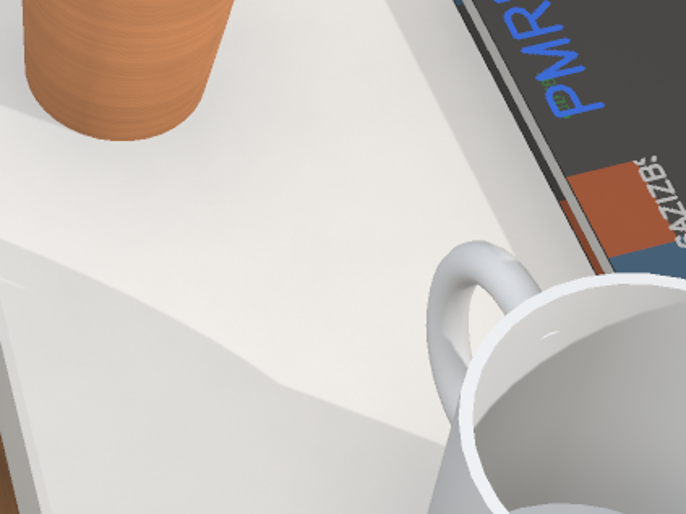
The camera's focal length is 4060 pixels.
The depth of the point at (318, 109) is 103 cm.
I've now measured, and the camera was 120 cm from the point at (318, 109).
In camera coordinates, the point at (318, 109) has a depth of 120 cm.
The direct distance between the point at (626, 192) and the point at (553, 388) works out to 12.4 cm.
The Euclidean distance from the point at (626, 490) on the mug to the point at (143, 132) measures 18.2 cm.
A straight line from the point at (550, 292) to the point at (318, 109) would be 18.4 cm long.
